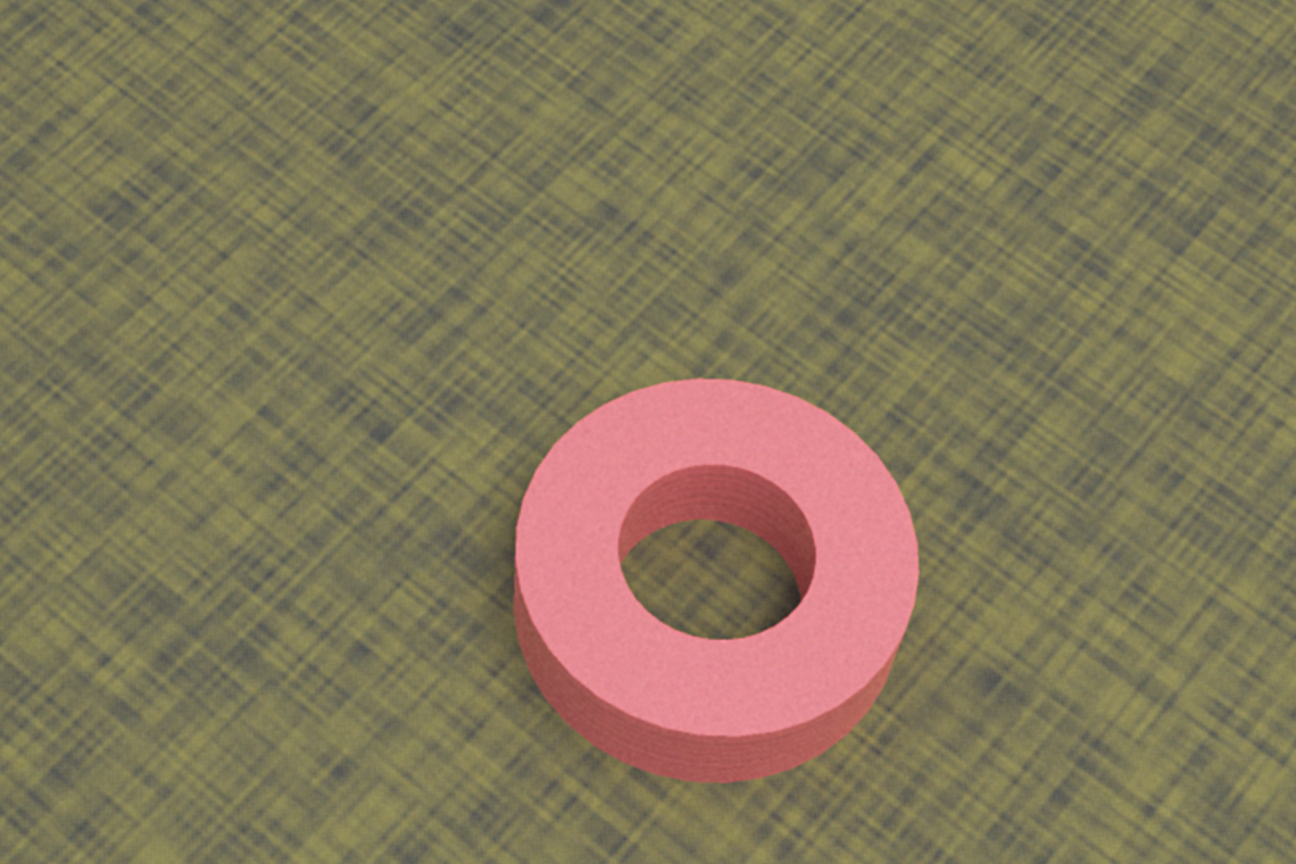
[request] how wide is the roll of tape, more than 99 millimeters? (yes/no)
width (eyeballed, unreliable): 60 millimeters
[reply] No
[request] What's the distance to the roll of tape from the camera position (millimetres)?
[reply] 398 millimeters
